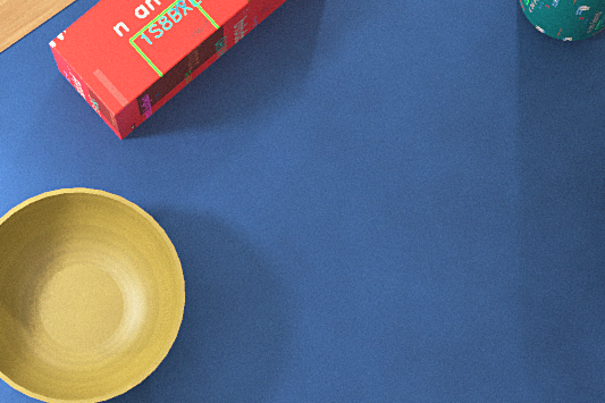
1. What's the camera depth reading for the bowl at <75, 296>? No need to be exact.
About 1.3 m
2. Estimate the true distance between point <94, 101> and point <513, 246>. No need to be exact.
About 0.3 m
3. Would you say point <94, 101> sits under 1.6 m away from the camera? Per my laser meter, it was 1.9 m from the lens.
No
